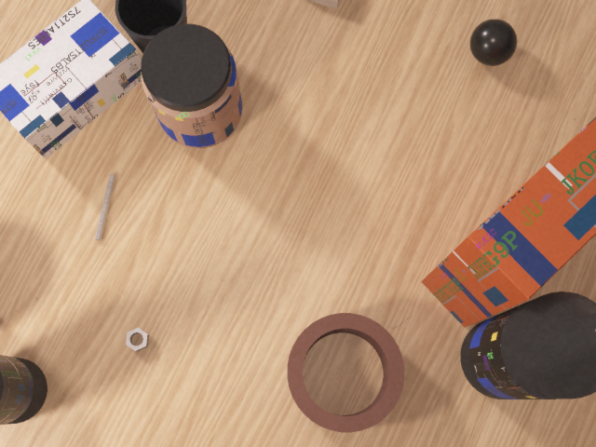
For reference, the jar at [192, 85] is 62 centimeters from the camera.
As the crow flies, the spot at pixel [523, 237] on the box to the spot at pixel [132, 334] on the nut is 34.1 centimeters.
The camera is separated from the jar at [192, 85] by 62 centimeters.
